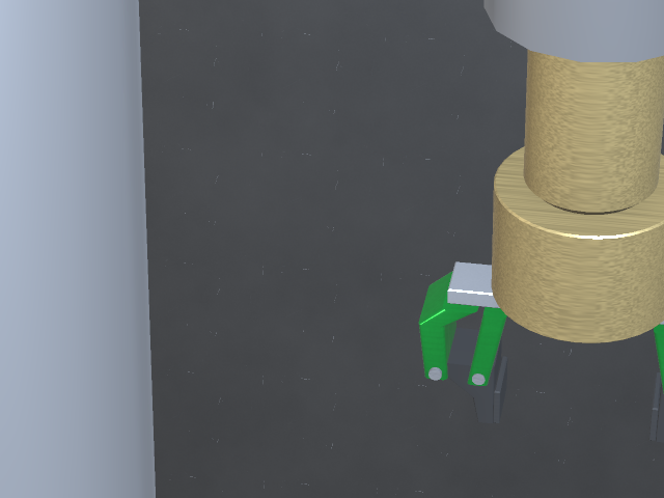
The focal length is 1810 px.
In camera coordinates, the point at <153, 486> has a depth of 34.6 centimeters.
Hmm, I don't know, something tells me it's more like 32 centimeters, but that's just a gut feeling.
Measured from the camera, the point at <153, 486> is 34.6 centimeters away.
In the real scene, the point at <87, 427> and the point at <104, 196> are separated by 4.1 centimeters, point to point.
